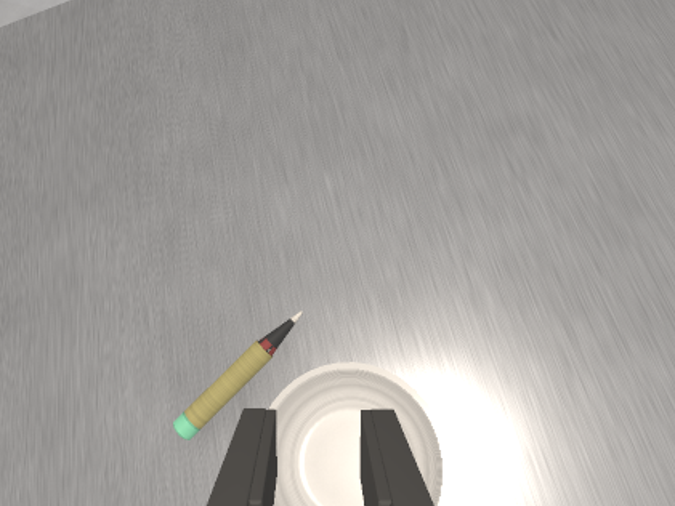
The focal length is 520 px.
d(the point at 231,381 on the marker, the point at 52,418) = 112 mm.
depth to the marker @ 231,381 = 260 mm.
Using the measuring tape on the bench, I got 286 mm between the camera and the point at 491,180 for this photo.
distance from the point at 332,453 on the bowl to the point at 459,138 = 181 mm.
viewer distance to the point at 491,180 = 286 mm.
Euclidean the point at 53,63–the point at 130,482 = 313 mm.
